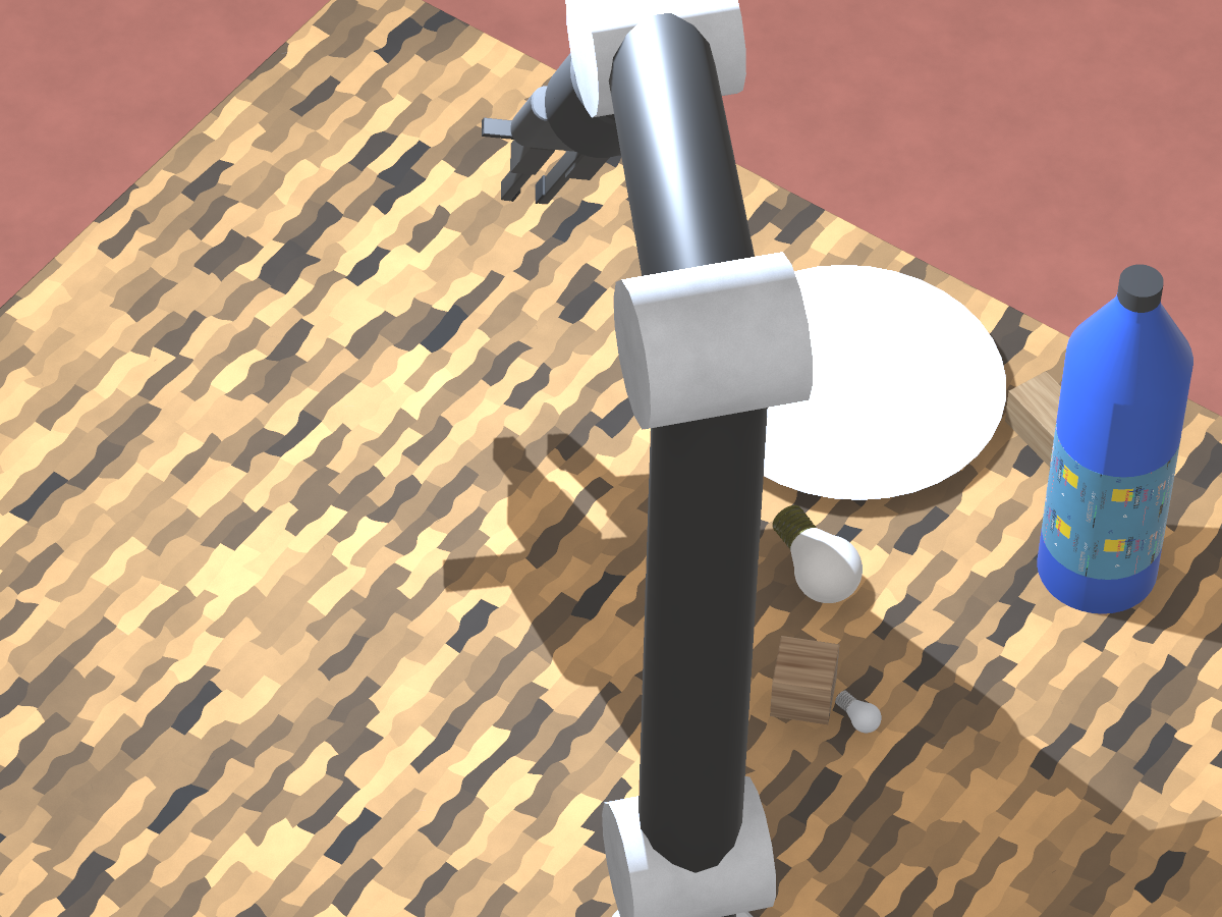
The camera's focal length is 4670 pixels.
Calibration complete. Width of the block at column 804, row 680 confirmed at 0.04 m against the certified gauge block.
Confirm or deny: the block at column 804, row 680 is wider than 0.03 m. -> Yep.
